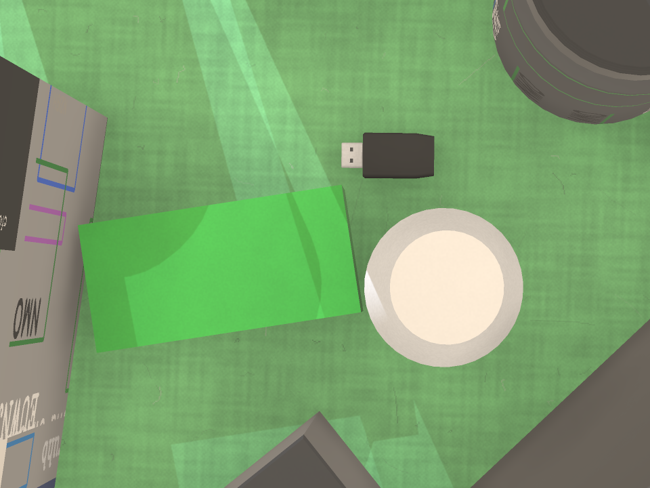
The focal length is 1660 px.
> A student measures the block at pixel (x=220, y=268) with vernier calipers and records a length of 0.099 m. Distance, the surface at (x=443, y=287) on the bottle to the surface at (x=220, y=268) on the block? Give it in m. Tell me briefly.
Straight line: 0.126 m.
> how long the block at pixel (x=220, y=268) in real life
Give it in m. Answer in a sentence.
It's 0.099 m.
